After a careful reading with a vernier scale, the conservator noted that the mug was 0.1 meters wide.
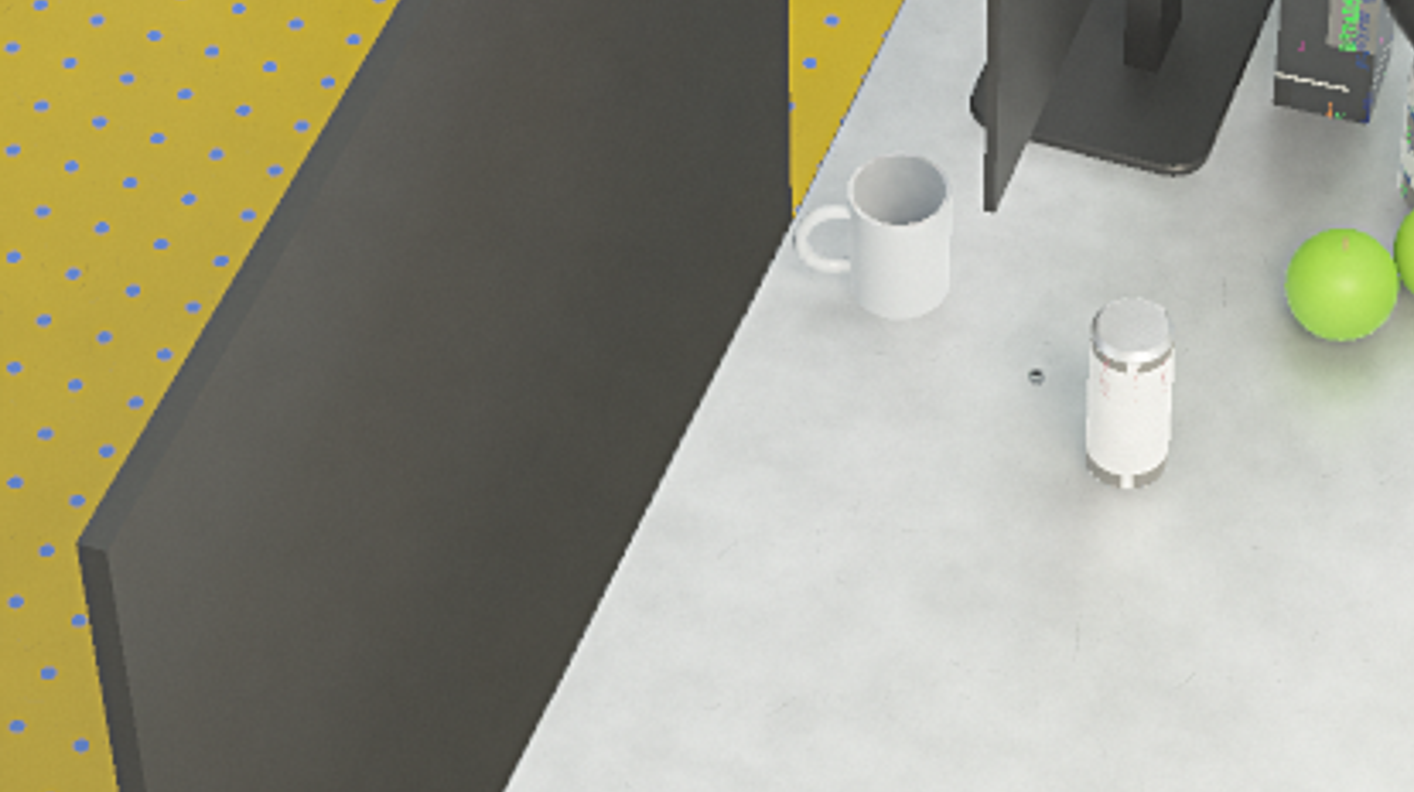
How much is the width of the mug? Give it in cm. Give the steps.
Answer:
Real span = 10.0 cm (as stated)
There's nothing to calculate: the width is 10.0 cm.
